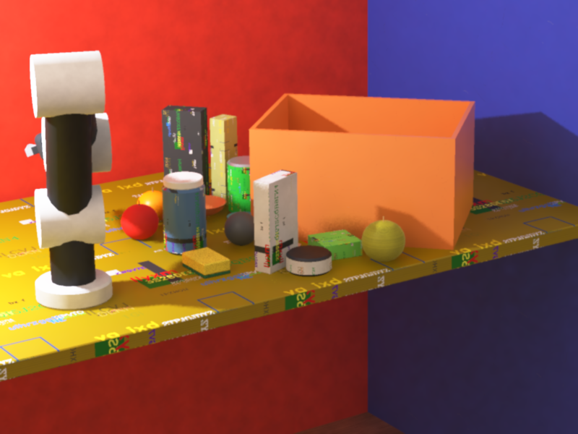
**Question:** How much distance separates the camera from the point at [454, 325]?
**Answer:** 3.89 meters.

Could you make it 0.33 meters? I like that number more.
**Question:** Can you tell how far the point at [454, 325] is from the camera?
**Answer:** 3.89 meters.

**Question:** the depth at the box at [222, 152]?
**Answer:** 3.45 meters.

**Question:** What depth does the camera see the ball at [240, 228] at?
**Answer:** 3.2 meters.

